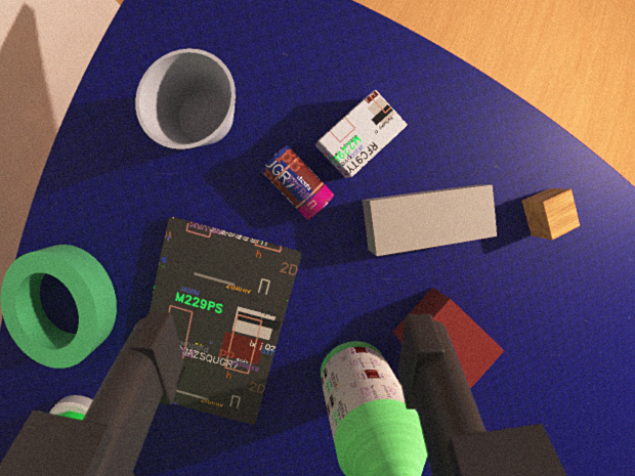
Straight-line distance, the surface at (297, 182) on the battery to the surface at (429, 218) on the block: 12 cm.
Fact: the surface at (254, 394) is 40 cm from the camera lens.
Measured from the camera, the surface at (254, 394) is 40 cm away.
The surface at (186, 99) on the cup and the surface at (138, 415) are 34 cm apart.
